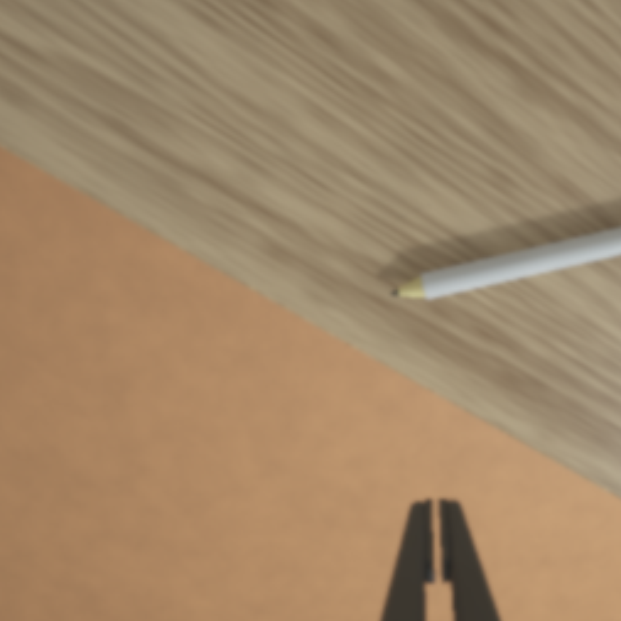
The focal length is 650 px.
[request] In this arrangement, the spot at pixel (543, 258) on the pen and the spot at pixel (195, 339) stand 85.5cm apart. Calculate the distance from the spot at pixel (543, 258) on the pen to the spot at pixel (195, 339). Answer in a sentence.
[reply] Measured in 3D, the distance from the spot at pixel (543, 258) on the pen to the spot at pixel (195, 339) is 85.5cm.
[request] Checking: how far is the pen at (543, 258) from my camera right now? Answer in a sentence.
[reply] The z-distance from the camera to the pen at (543, 258) is 16.2cm.
